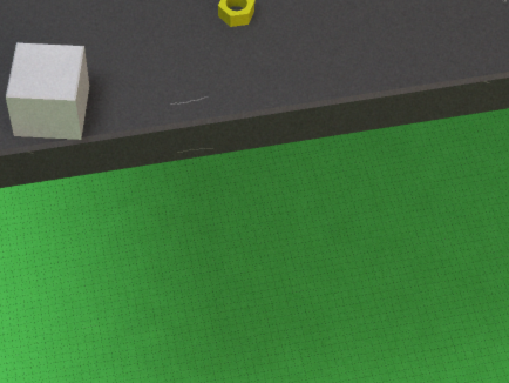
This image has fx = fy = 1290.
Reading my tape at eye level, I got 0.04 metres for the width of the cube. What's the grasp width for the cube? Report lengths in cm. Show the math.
Real size: about 4.0 cm (your figure)
There's nothing to calculate: the width is 4.0 cm.
